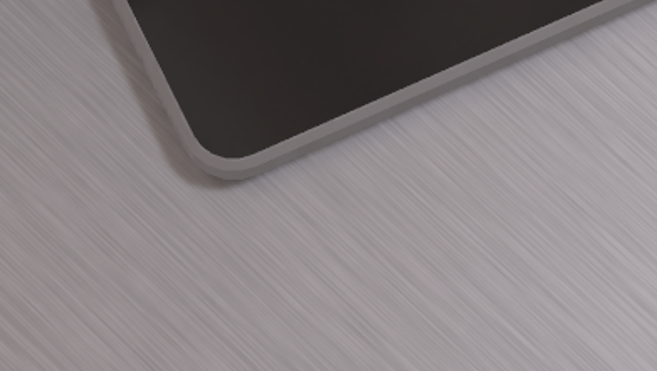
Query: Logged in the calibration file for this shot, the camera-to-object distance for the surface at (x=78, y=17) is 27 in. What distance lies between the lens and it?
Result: 27 in
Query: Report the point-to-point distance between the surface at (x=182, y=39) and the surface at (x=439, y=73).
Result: 2 in
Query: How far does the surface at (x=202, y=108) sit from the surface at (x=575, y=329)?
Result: 3.4 in
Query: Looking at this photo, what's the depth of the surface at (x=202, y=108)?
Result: 26.4 in
